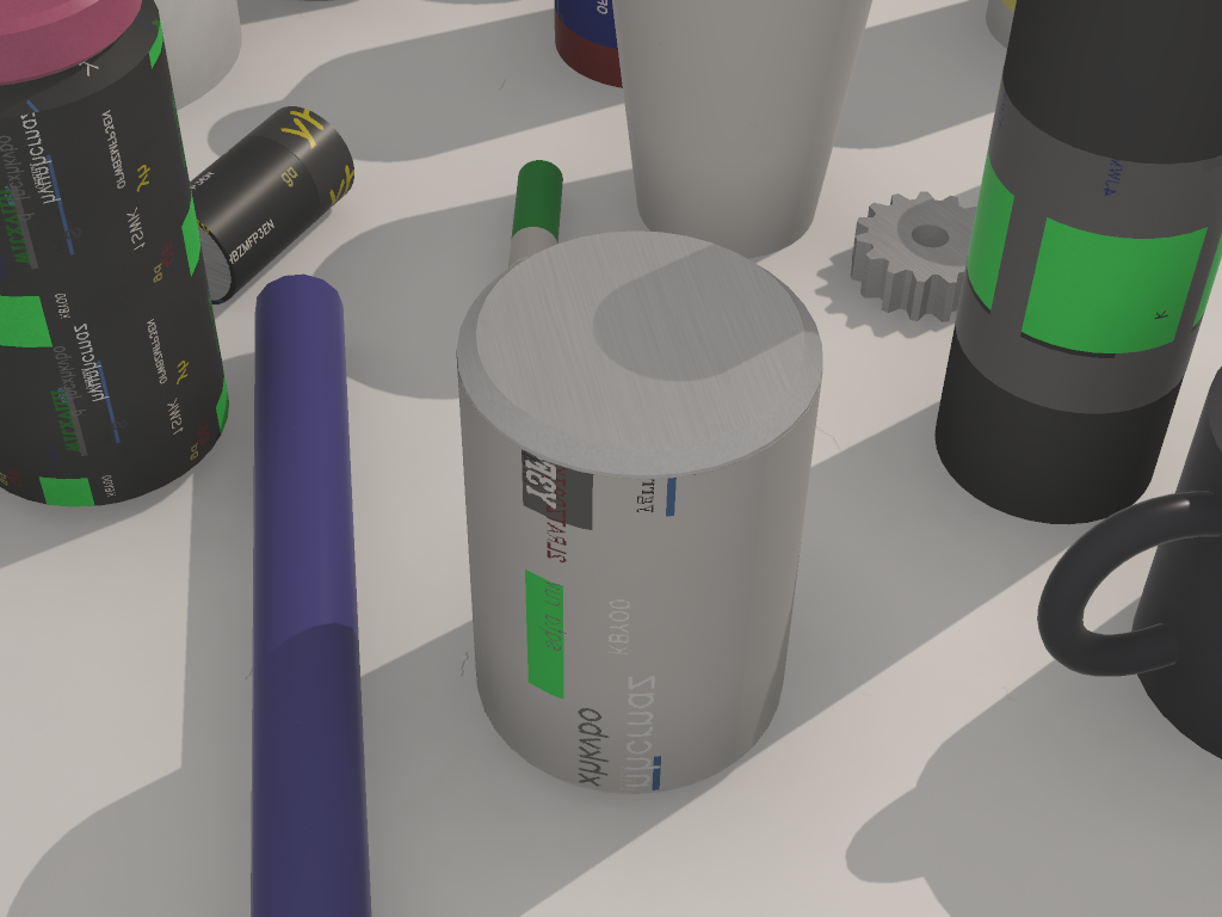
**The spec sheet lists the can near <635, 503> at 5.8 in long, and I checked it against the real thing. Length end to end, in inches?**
5.8 in

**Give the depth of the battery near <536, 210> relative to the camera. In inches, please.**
25.4 in

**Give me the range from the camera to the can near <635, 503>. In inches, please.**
16 in

